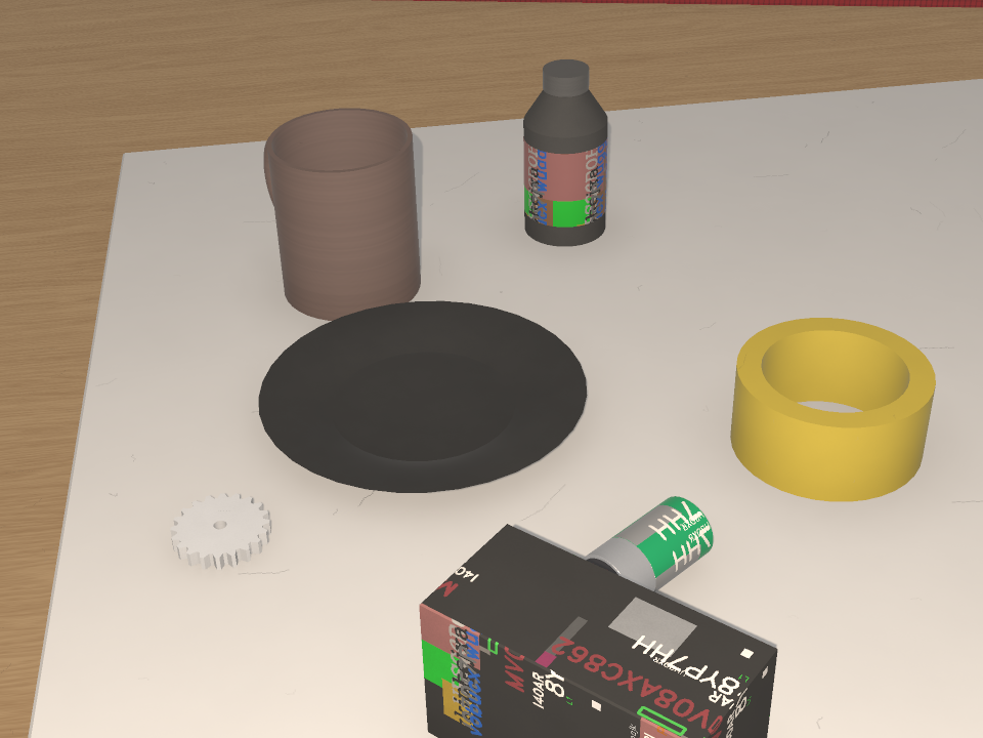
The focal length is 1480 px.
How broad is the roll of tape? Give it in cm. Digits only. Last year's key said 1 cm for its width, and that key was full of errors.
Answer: 9.8
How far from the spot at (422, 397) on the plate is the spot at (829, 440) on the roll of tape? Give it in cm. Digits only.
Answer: 23.3
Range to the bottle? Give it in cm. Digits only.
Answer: 96
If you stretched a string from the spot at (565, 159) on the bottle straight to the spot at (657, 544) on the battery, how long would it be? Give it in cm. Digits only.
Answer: 33.8
